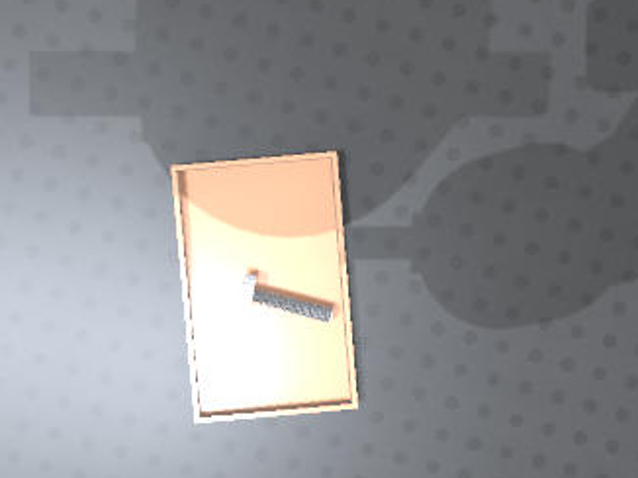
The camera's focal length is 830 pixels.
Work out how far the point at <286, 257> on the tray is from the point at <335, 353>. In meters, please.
0.054m.
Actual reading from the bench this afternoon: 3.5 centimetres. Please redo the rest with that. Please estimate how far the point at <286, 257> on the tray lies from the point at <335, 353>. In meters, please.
0.035m.
